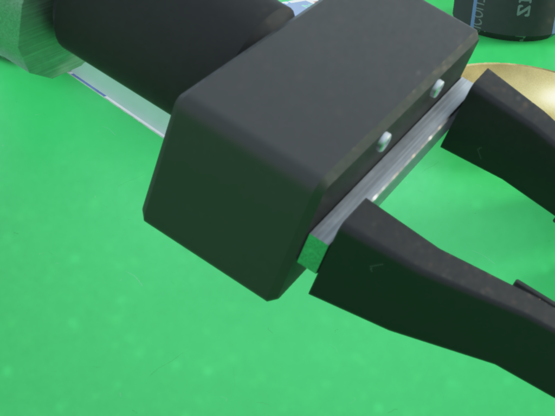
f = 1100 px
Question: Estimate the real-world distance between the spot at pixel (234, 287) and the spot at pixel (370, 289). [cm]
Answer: 25.9

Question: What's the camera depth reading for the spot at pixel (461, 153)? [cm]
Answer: 30.7

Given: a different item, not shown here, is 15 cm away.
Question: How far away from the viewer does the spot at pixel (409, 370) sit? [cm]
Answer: 44.7

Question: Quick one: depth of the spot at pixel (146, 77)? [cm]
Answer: 28

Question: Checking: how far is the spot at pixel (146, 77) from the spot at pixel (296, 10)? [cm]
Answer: 52.8

